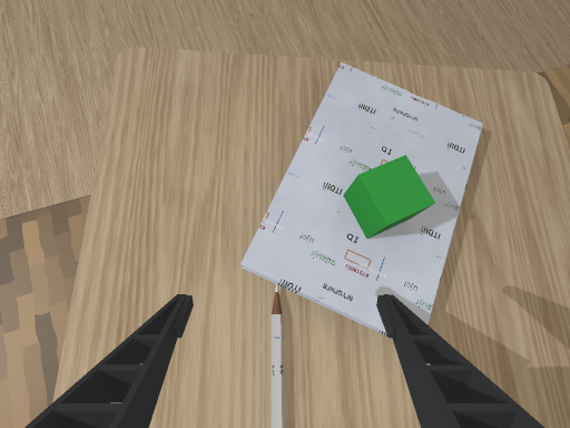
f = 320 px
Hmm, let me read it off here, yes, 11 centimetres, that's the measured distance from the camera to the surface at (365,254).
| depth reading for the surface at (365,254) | 11 centimetres |
